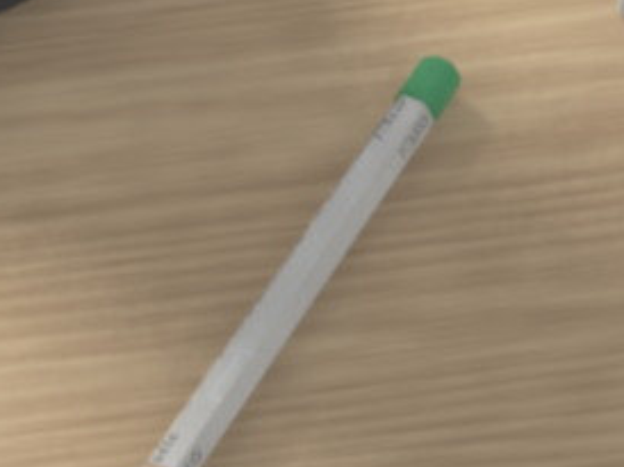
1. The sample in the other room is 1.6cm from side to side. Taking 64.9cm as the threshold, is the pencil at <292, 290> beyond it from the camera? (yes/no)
Yes
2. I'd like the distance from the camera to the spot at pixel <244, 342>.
~79.2cm
